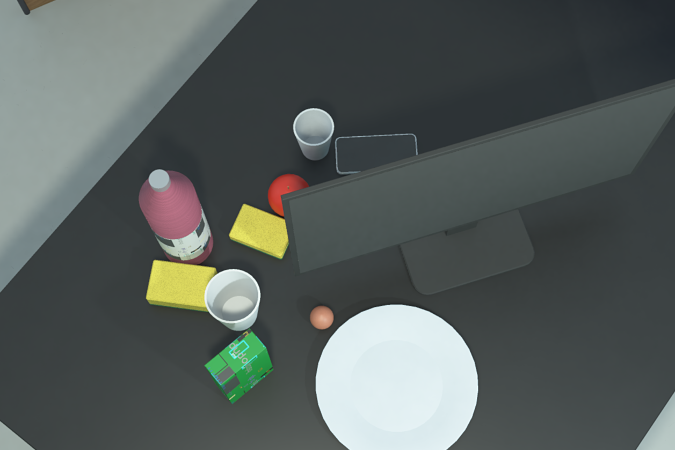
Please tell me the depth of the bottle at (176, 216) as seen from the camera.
Approximately 1.71 metres
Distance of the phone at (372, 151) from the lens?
Approximately 1.99 metres
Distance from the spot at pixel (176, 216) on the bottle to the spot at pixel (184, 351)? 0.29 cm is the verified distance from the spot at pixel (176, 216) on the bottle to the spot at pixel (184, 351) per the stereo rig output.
Roughly 0.29 metres. The 0.29 cm figure must have the wrong number or unit.
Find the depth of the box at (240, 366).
Approximately 1.7 metres
